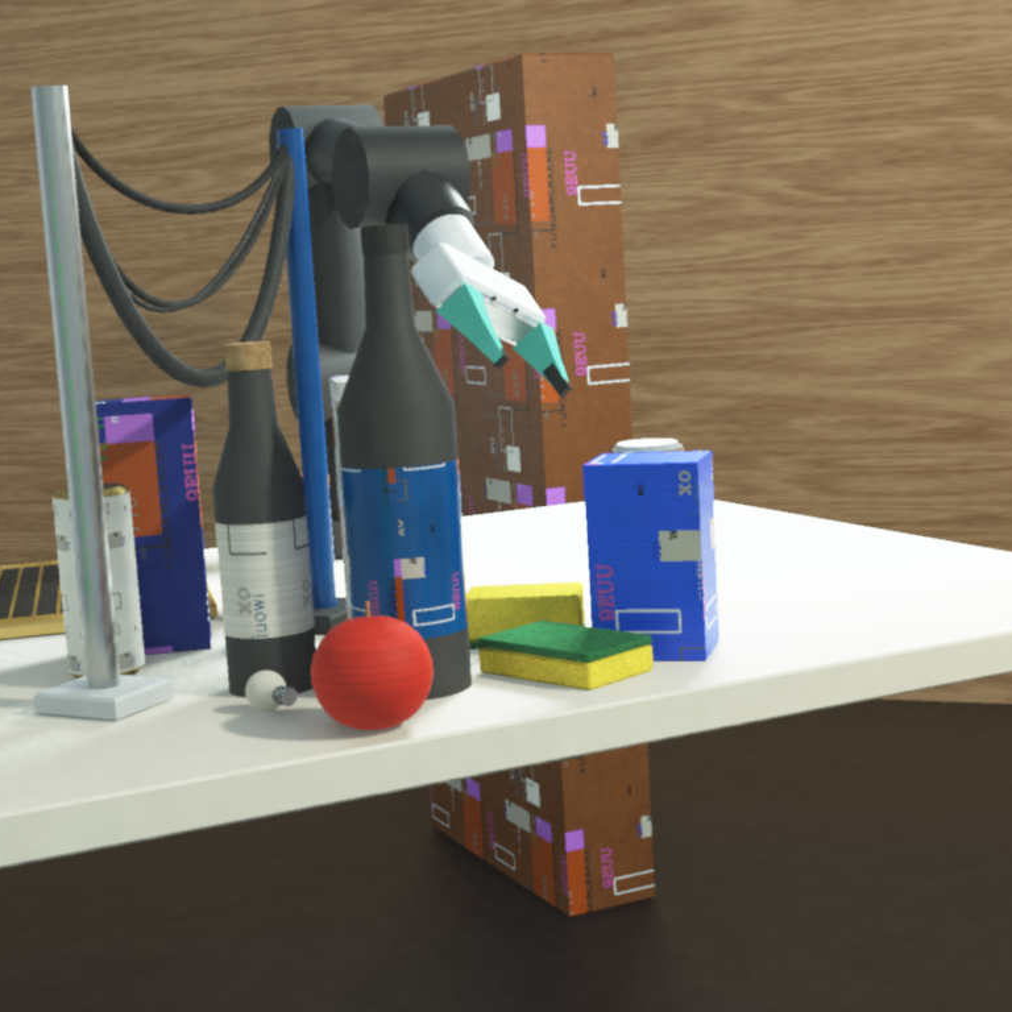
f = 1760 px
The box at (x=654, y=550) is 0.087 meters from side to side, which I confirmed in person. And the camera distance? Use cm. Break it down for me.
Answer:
True size ≈ 8.7 cm (as stated)
Edges: (588, 560), (715, 554)
Apparent size = √((715 − 588)² + (560 − 554)²) = 127 px
Depth = focal length × true size ÷ apparent size = 1760 × 8.7 ÷ 127 = 120.6 cm
